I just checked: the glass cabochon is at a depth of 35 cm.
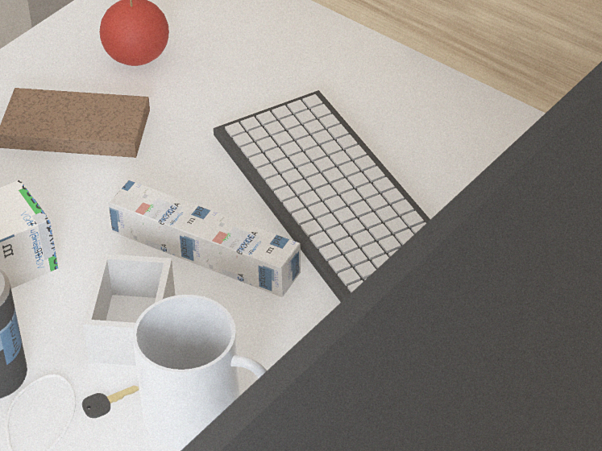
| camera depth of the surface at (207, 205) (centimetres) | 161 |
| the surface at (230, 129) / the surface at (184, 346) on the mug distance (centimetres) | 33 |
